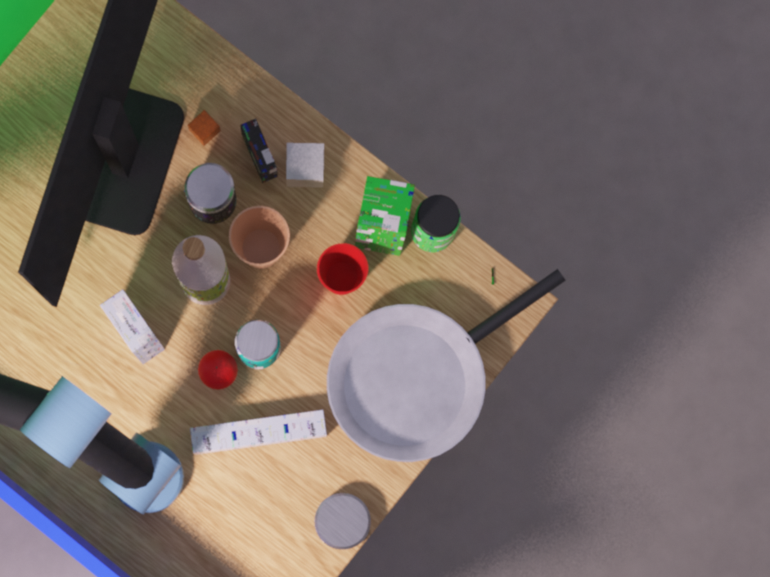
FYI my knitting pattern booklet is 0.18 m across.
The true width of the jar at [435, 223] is 0.07 m.
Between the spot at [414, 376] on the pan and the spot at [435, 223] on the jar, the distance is 0.25 m.
